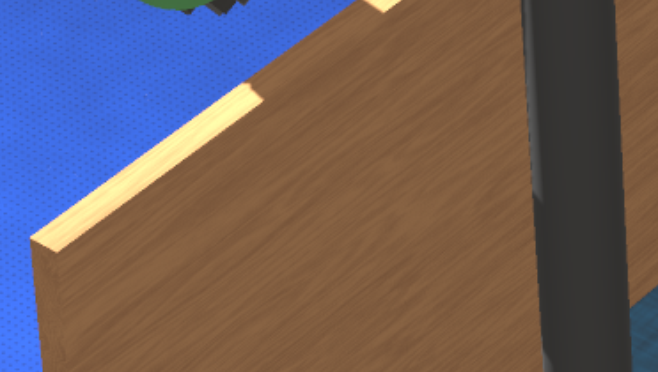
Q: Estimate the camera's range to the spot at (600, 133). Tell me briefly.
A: The range from the camera to the spot at (600, 133) is 2.16 meters.
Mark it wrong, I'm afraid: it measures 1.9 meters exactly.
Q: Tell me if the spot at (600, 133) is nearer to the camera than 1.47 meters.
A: no
